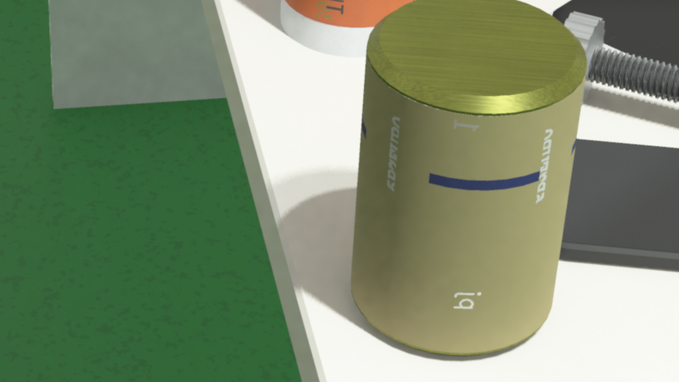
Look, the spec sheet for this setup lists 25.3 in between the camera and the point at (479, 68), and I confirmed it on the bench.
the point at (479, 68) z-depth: 25.3 in
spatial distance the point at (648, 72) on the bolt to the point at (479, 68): 7.2 in
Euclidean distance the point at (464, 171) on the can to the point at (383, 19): 2.5 in
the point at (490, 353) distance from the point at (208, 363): 53.6 in
